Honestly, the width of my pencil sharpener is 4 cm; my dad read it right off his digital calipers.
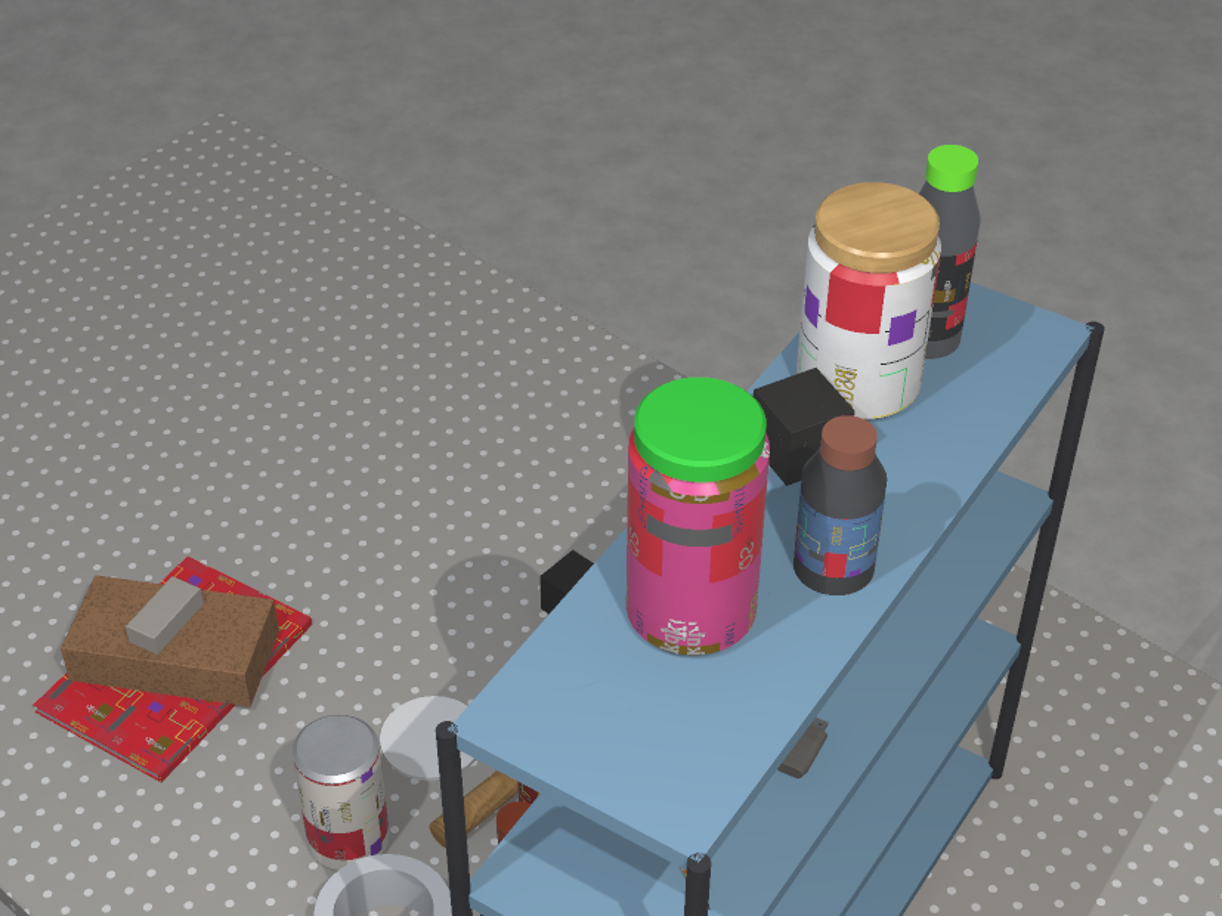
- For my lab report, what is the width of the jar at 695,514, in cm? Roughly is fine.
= 7
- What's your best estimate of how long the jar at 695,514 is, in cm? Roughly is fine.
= 16
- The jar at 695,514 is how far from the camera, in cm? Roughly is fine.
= 107
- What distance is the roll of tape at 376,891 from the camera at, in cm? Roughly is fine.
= 160
